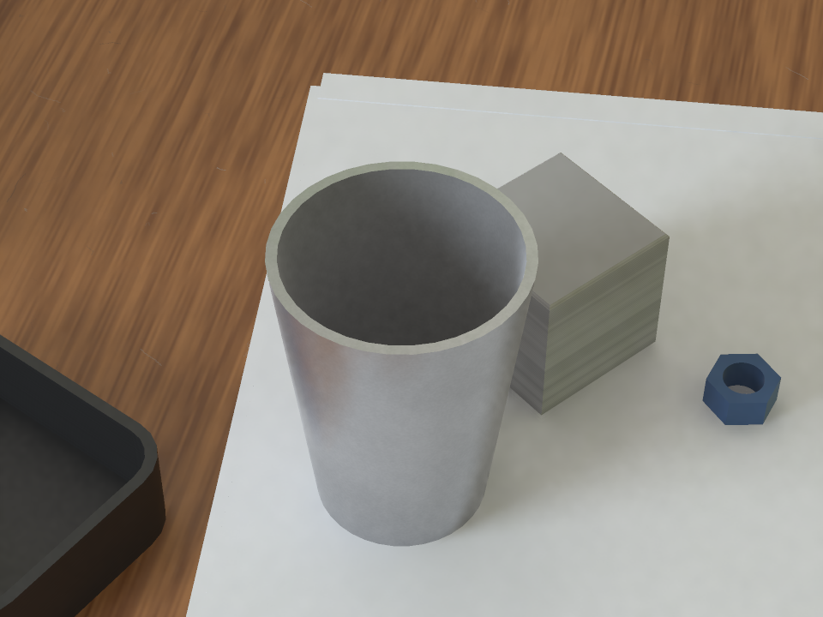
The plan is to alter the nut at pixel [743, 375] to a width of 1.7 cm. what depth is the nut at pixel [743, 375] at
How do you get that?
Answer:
True size ≈ 2.1 cm
Endpoints: (705, 389), (777, 389)
Size in the image = 777 − 705 = 72 px
Focal length ≈ 2020 px
Depth = focal length × true size / size in the image = 2020 × 2.1 / 72 = 58.9 cm
